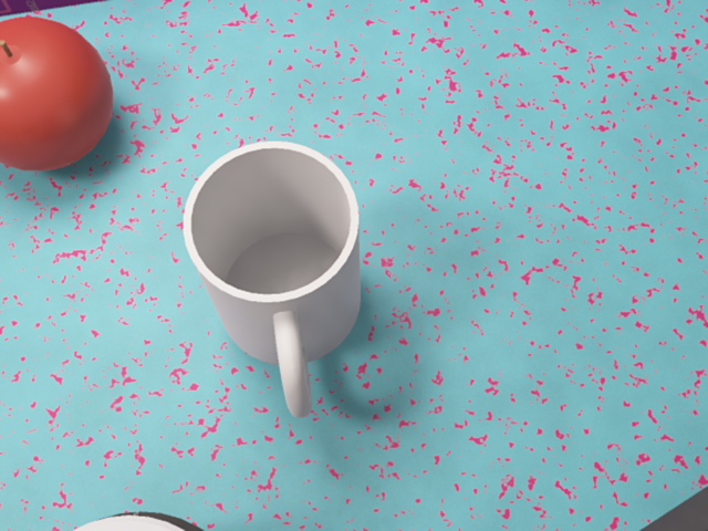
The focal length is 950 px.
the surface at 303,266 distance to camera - 47.6 centimetres
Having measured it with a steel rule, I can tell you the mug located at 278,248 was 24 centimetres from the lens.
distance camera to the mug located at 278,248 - 24 centimetres
